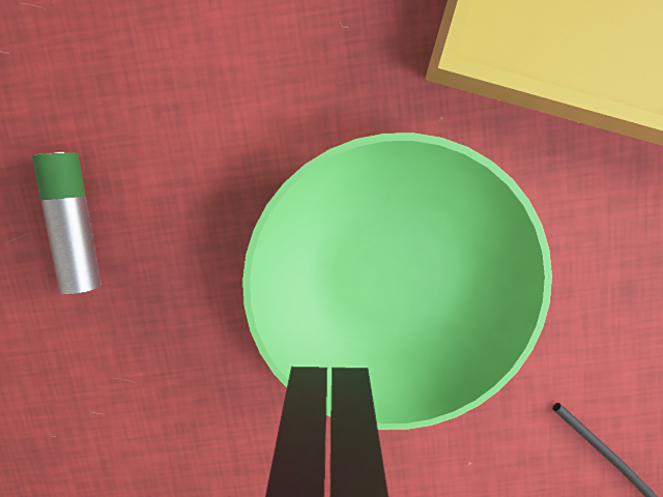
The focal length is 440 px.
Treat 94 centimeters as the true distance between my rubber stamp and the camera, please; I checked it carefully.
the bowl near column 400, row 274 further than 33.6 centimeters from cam no
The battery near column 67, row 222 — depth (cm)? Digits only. 20.3
